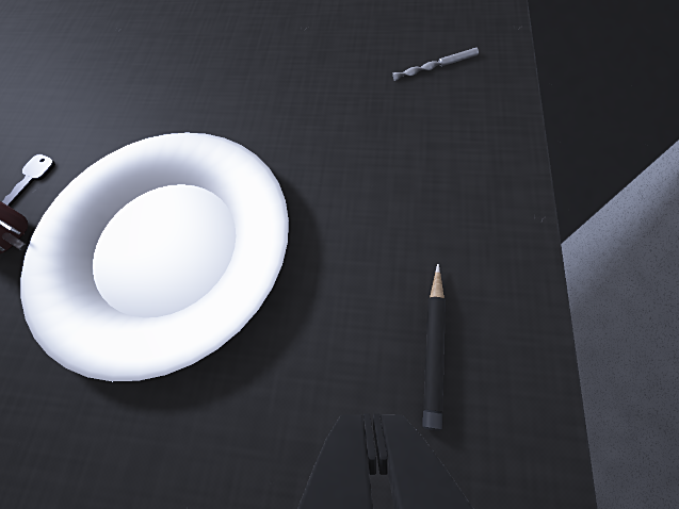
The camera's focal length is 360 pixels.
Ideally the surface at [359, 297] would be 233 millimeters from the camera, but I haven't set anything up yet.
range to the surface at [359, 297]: 203 millimeters
